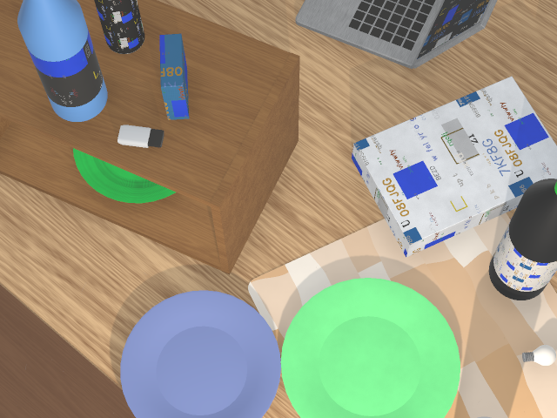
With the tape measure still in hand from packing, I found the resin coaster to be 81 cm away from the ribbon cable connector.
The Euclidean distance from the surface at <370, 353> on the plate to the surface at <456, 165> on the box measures 31 cm.
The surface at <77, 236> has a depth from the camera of 159 cm.
